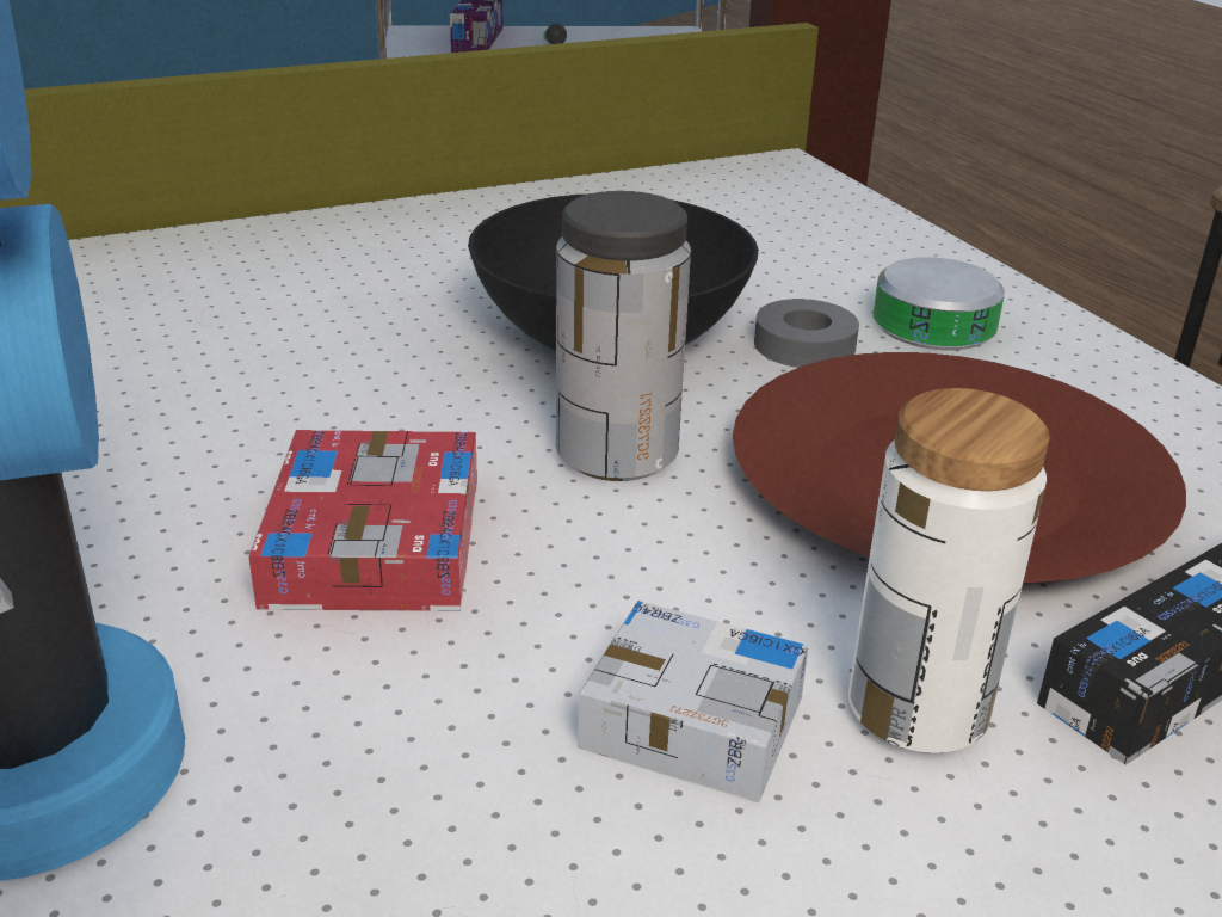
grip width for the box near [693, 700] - 8 cm
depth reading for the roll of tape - 85 cm
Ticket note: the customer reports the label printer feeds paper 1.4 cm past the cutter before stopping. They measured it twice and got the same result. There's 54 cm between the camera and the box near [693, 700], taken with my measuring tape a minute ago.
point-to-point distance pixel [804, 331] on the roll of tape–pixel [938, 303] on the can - 9 cm
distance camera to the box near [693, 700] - 54 cm
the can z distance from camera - 88 cm
